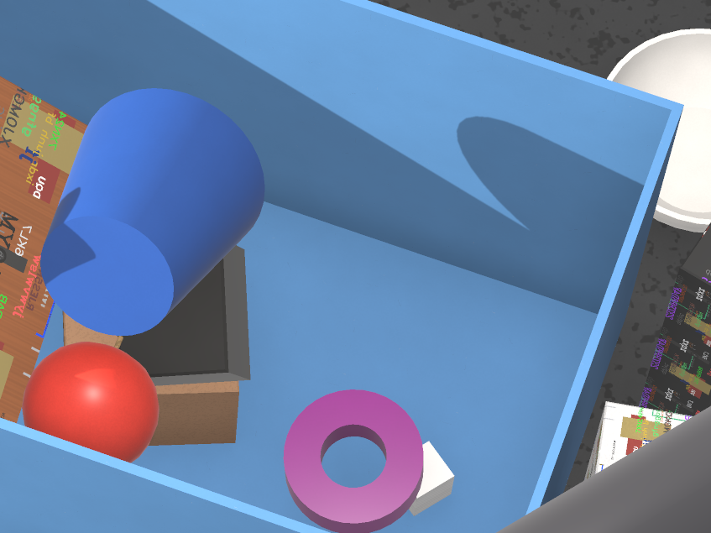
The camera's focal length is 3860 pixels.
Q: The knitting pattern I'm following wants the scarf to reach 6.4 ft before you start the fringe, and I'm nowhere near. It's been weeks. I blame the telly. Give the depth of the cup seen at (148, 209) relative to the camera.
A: 5.5 ft
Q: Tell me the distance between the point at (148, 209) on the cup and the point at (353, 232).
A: 0.9 ft
